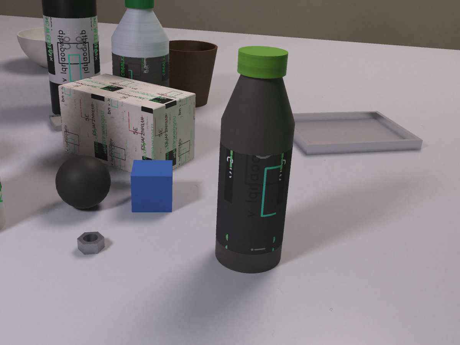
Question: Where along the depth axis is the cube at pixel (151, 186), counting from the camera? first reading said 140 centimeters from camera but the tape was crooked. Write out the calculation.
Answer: Actual size ≈ 3.2 cm
Edge pixels: (131, 186), (172, 186)
Size in pixels = 172 − 131 = 41 px
Focal length ≈ 520 px
Distance = focal length × actual size / size in pixels = 520 × 3.2 / 41 = 40.6 cm
